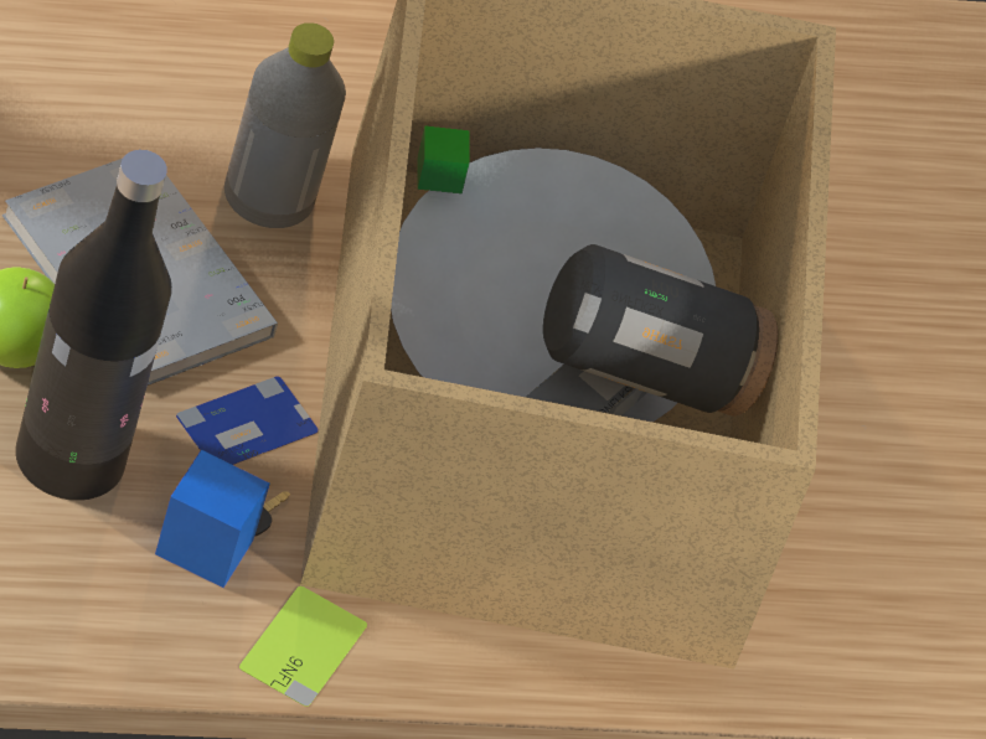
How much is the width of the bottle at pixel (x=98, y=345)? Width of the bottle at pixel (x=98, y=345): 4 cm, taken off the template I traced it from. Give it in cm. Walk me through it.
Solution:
Physical span = 4.0 cm (as stated)
There's nothing to calculate: the width is 4.0 cm.
